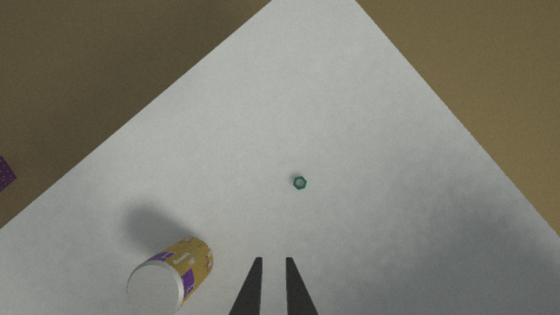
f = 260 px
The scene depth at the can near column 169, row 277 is 0.313m.
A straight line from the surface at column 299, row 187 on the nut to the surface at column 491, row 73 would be 1.348m long.
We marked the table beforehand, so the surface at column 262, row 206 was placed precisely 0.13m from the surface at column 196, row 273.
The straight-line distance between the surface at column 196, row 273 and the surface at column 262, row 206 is 0.13m.
